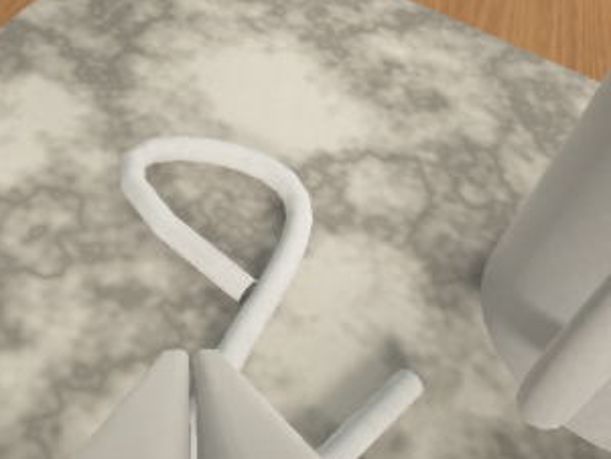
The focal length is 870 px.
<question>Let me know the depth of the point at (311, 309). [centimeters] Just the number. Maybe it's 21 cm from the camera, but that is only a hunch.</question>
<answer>21.6</answer>
